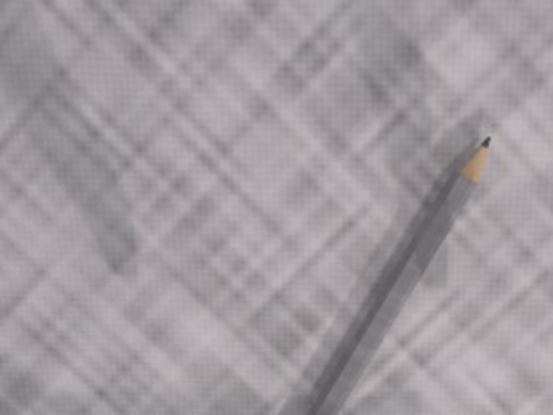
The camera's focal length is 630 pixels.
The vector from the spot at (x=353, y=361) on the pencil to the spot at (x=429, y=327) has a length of 0.9 inches.
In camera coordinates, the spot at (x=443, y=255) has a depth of 6.4 inches.
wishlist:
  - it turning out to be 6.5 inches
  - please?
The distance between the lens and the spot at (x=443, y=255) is 6.4 inches.
